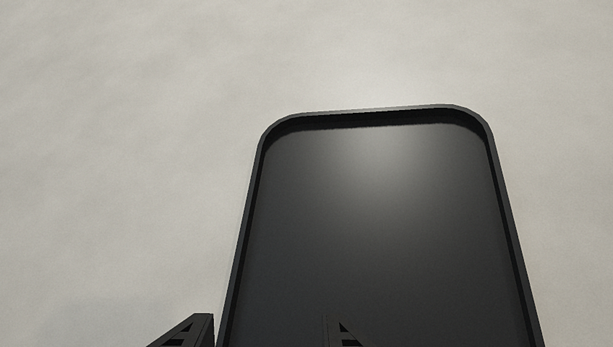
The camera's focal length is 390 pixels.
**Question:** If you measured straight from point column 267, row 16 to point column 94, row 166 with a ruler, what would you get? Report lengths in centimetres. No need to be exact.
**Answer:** 19

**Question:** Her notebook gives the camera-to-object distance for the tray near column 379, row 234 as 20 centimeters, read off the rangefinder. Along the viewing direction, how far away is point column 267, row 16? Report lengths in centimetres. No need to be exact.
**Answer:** 34

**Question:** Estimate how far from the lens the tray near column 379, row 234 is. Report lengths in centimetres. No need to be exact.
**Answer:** 20

